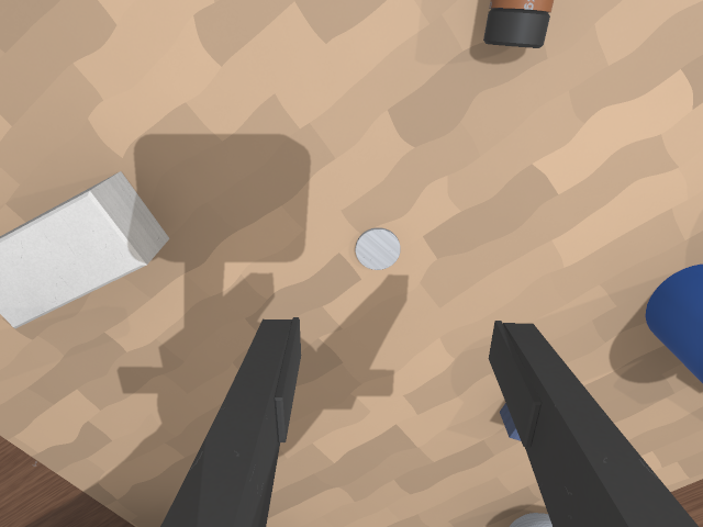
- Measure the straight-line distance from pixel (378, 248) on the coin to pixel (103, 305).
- approximately 4.8 inches
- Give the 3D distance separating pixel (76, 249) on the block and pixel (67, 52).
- approximately 2.6 inches
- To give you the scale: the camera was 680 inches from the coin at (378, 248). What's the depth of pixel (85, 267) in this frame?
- approximately 6.6 inches
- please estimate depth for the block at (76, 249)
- approximately 6.5 inches
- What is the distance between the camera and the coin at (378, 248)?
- I think there's been a mix-up: it looks like 7.5 inches, not 680 inches.
